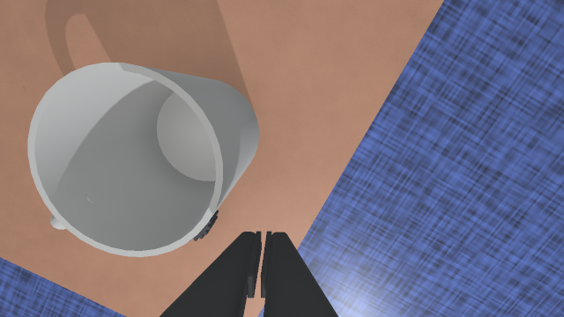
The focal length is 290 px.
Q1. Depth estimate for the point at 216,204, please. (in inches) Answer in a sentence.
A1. The scene depth at the point at 216,204 is 4.7 inches.

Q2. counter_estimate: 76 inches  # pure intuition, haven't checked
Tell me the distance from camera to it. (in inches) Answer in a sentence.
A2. The range from the camera to the point at 216,204 is 4.7 inches.

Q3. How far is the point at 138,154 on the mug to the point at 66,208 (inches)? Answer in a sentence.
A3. The point at 138,154 on the mug and the point at 66,208 are 2.8 inches apart.

